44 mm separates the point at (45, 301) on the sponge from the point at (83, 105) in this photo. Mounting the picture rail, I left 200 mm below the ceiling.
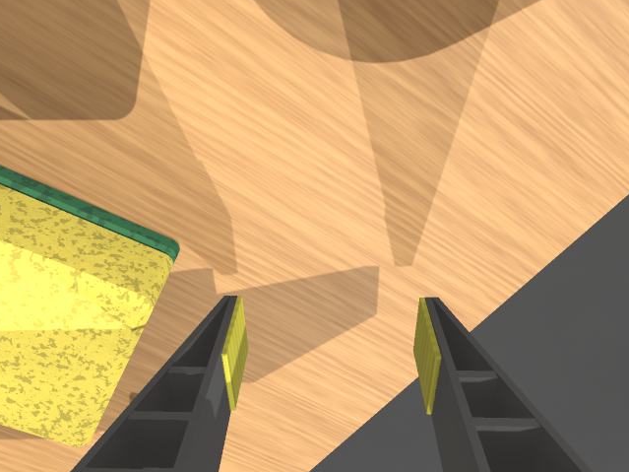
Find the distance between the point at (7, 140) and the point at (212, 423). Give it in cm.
8.1 cm
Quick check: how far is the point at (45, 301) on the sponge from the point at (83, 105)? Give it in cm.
4.4 cm
